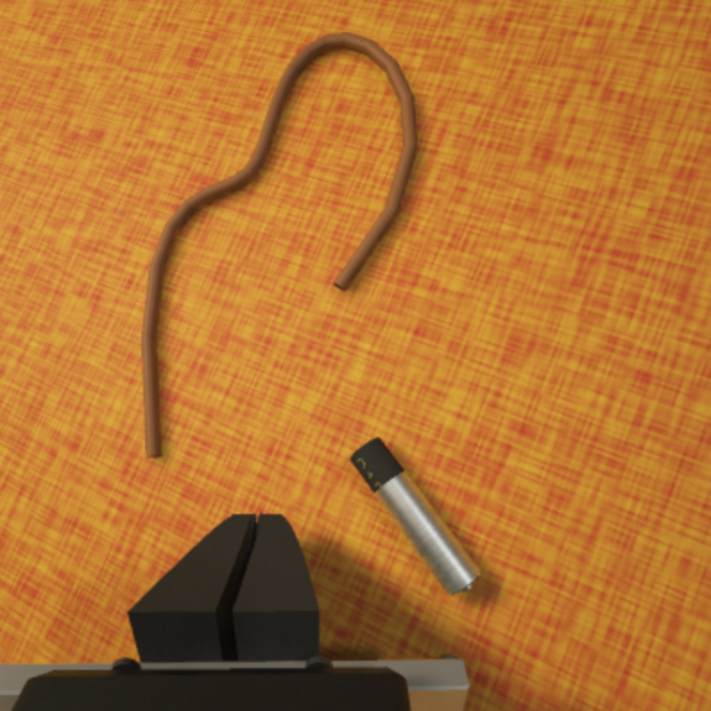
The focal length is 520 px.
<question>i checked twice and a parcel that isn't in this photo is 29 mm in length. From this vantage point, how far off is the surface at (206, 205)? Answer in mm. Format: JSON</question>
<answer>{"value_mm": 181}</answer>
